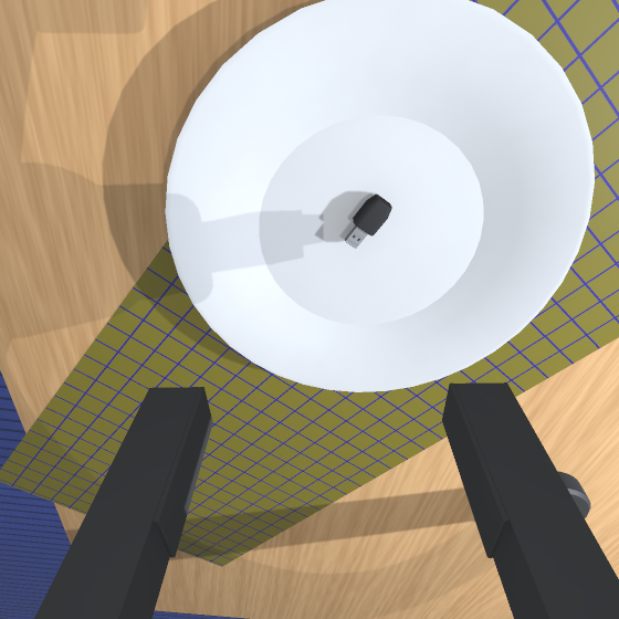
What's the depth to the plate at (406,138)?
The plate at (406,138) sits about 0.209 metres away.

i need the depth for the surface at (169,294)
About 0.273 metres from the camera.

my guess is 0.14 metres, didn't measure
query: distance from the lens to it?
0.273 metres, roughly.

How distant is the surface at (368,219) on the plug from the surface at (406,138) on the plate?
Just about 0.045 metres.

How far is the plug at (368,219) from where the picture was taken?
0.222 metres.

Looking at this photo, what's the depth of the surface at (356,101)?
Maybe 0.197 metres.

